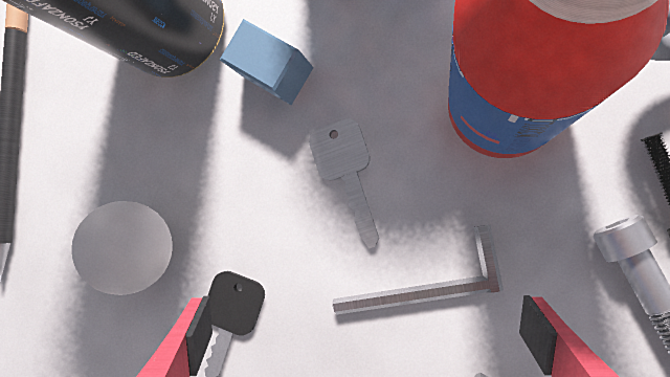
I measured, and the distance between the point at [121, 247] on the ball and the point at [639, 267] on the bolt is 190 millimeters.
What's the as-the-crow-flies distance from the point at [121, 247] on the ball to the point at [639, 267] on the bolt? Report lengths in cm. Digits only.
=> 19
